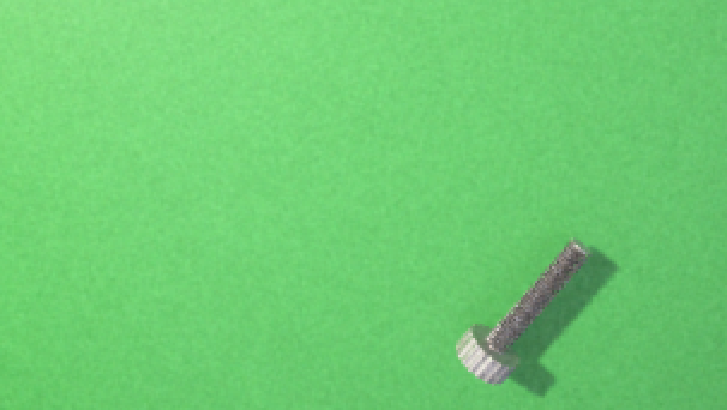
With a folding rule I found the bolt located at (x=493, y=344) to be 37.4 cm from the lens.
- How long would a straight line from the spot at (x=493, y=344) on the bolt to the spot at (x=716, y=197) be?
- 13.6 cm.
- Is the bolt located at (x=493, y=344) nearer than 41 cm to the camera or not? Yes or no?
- Yes.
